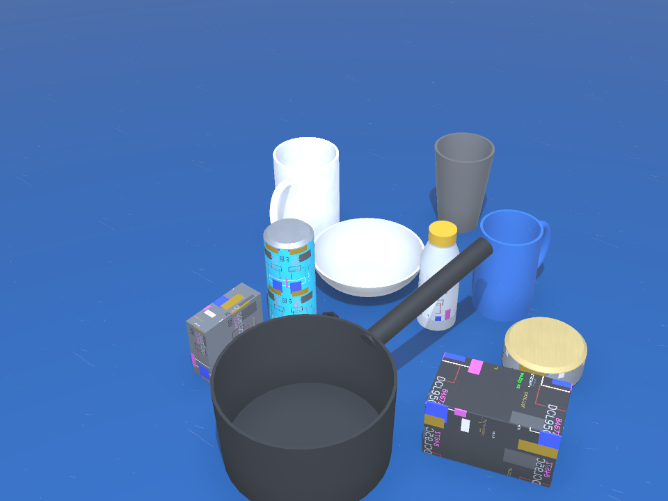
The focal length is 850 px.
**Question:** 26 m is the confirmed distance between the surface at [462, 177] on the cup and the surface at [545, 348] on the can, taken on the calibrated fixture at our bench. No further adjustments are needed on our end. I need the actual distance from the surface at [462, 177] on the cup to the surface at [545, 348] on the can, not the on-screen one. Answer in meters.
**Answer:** Roughly 0.258 m. The 26 m figure must have the wrong number or unit.

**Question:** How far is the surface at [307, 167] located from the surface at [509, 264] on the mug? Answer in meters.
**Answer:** About 0.317 m.

